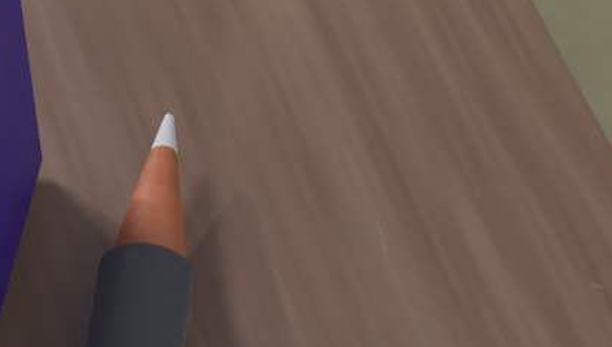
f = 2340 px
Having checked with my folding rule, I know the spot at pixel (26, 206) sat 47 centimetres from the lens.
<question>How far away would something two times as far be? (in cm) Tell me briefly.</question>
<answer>It works out to 94 centimetres.</answer>
